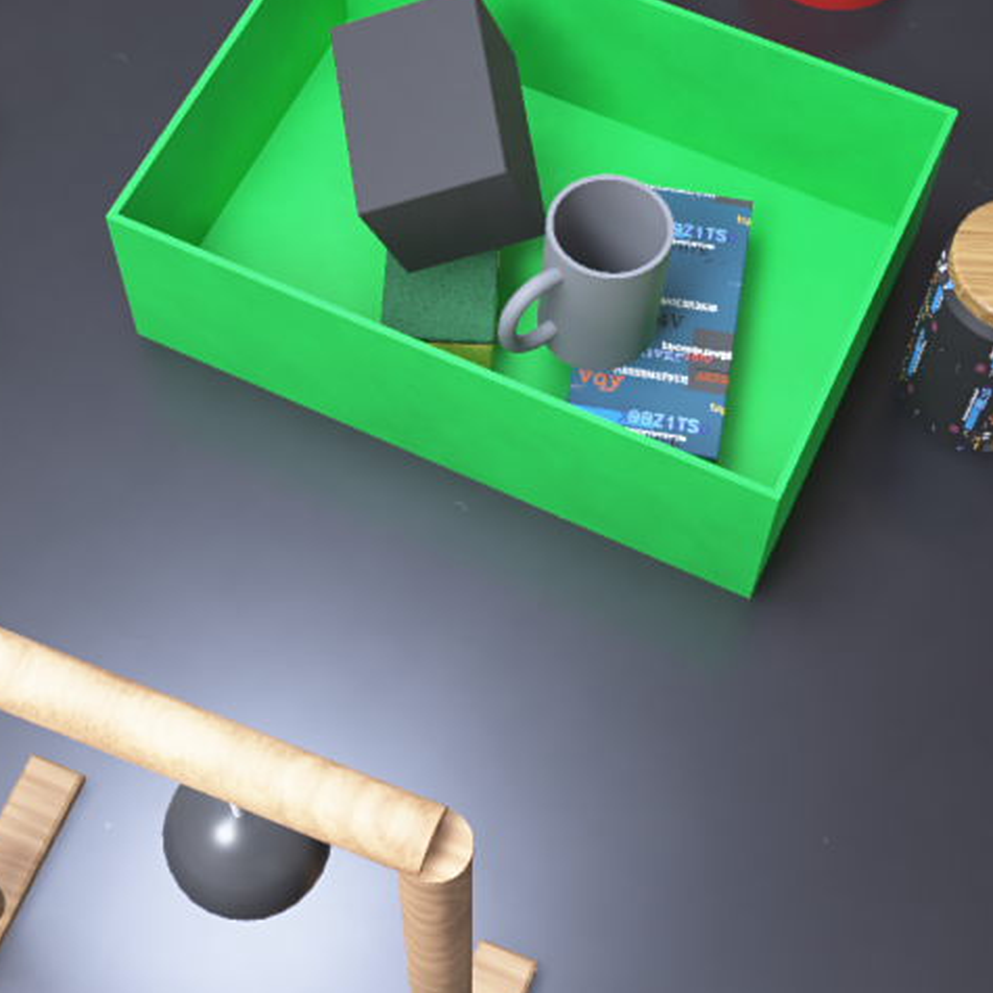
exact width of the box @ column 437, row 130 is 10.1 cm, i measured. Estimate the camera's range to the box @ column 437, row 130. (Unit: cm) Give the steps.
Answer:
True span = 10.1 cm (as stated)
Edge pixels: (348, 145), (525, 112)
Span in pixels = sqrt((525 - 348)**2 + (145 - 112)**2) = 180 px
Focal length ~ 2070 px
Depth = focal length * true span / span in pixels = 2070 * 10.1 / 180 = 116.2 cm
